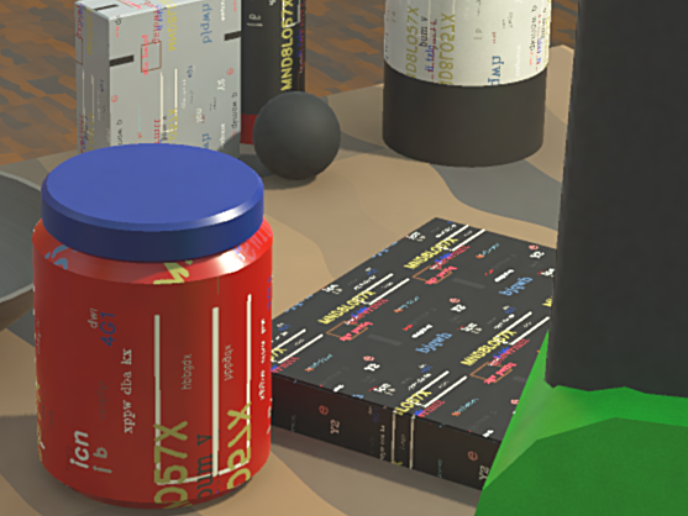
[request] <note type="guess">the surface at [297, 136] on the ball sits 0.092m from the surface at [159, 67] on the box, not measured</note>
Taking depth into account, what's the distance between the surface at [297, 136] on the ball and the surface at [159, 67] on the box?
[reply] 0.068m
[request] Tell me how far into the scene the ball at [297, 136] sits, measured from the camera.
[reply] 1.3m
